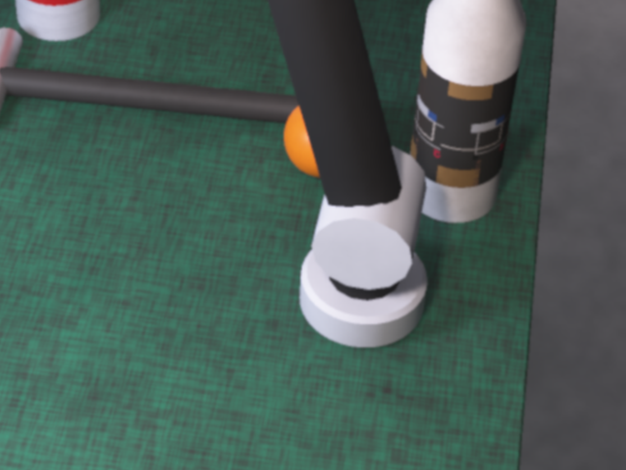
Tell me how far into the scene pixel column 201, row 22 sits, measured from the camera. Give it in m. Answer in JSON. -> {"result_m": 1.6}
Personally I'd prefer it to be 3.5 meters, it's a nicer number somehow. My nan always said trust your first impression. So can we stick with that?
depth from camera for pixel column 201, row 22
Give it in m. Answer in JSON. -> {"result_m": 1.6}
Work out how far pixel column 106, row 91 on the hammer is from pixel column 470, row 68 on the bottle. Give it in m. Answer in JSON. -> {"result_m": 0.3}
